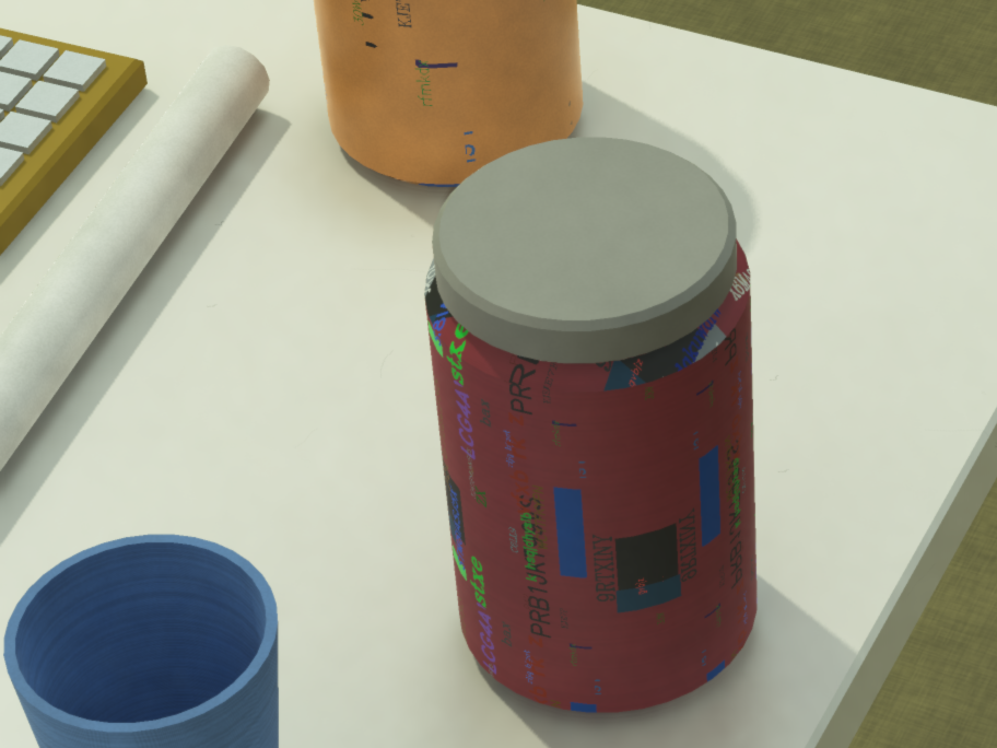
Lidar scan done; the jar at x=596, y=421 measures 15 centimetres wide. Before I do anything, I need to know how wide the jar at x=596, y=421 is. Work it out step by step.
Real size: about 15.0 cm (given)
No estimate is needed, so the answer is 15.0 cm.
